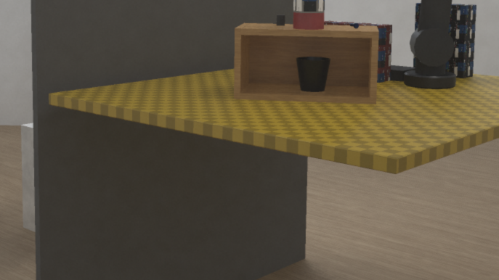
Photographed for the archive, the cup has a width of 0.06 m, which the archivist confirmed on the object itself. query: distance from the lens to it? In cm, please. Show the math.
Physical size = 6.0 cm (from the question)
Endpoints: (298, 74), (327, 74)
Size in the image = 327 - 298 = 29 px
Focal length ~ 840 px
Distance = focal length * physical size / size in the image = 840 * 6.0 / 29 = 173.8 cm
